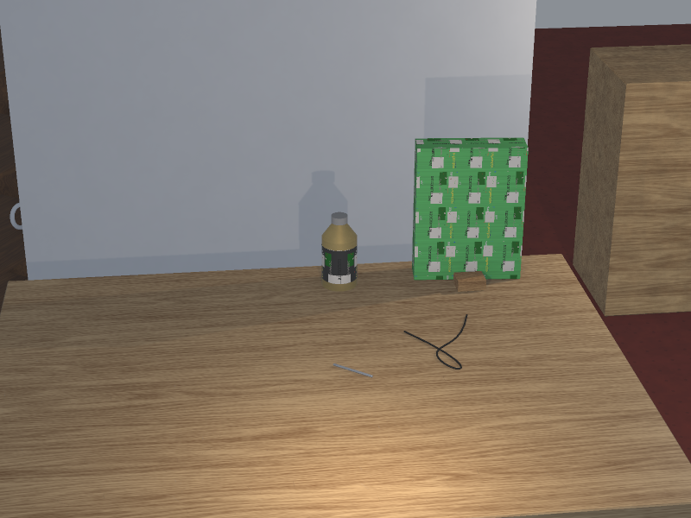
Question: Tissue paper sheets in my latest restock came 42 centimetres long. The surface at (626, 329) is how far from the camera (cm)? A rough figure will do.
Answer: The z-distance from the camera to the surface at (626, 329) is 404 centimetres.

